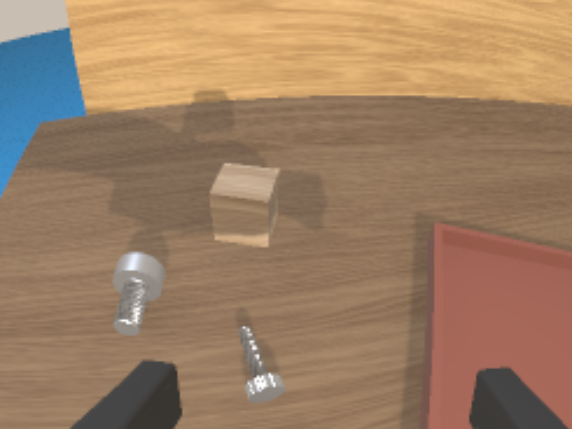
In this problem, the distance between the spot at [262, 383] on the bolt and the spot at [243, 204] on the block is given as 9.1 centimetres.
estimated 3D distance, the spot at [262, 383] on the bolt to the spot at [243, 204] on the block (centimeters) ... 9.1
